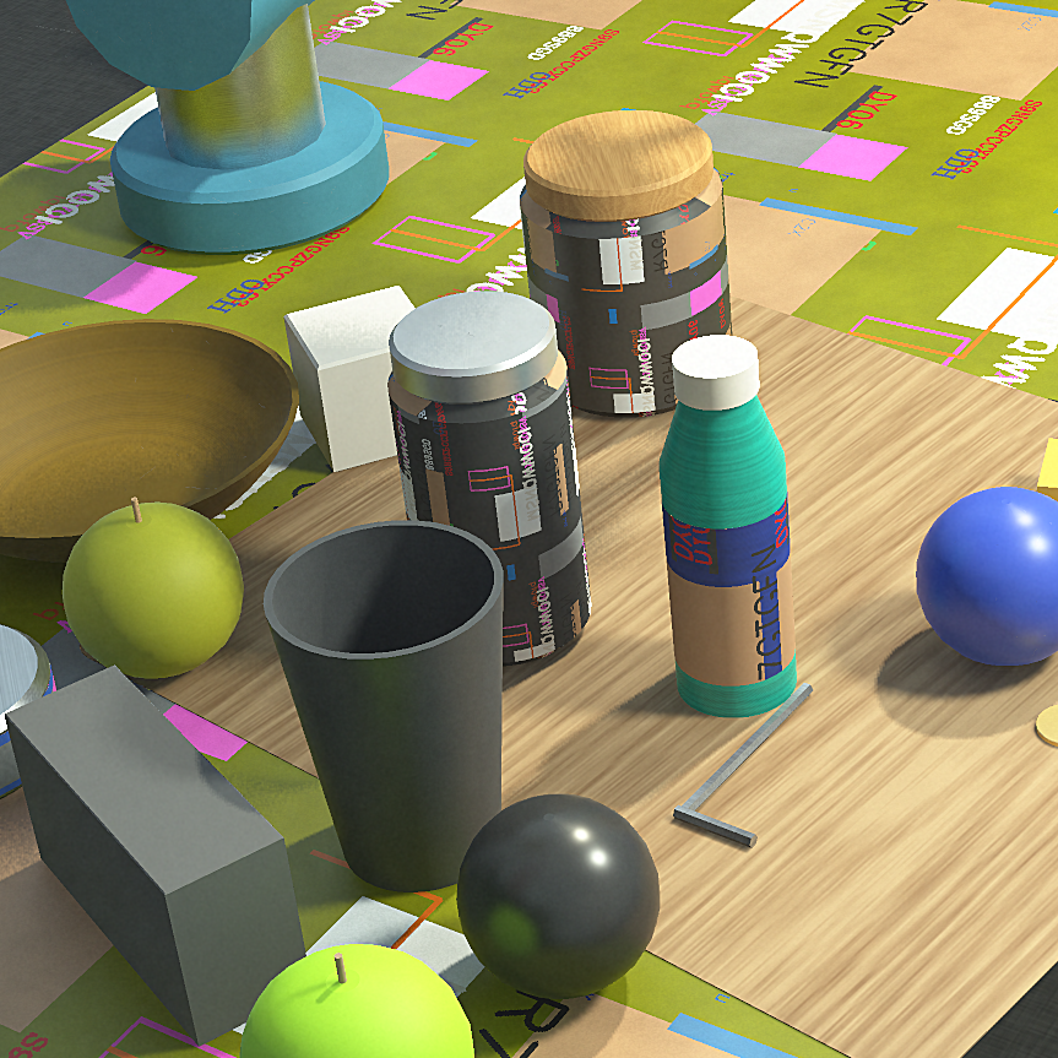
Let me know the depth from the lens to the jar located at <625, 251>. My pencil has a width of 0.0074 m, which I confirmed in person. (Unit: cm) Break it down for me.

Physical span ≈ 8.6 cm
Opposite edges: (527, 270), (726, 257)
Span in pixels = √((726 − 527)² + (270 − 257)²) = 199 px
Focal length ≈ 2730 px
Depth = focal length × physical span ÷ span in pixels = 2730 × 8.6 ÷ 199 = 118.0 cm
